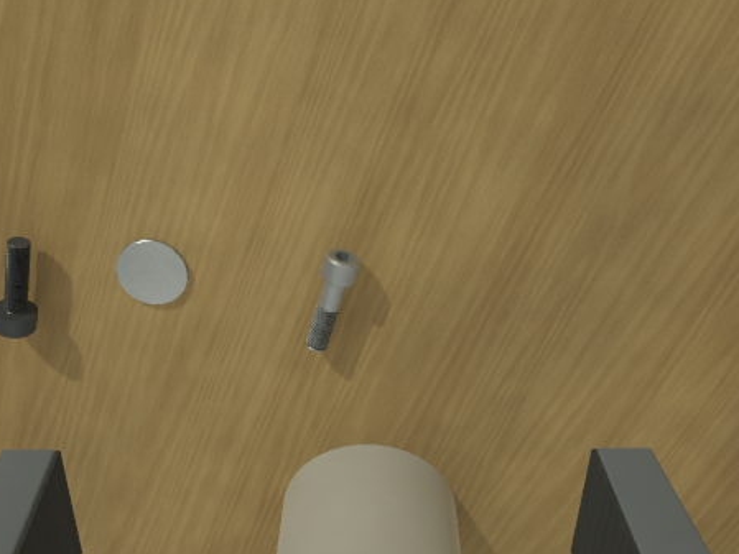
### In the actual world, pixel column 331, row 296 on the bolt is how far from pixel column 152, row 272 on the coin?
6.3 centimetres

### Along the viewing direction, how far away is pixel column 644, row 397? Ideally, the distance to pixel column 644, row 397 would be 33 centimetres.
31 centimetres

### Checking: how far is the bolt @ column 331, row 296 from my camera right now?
27.9 centimetres

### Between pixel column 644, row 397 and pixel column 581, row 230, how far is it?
7.4 centimetres

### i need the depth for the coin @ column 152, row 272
28.4 centimetres

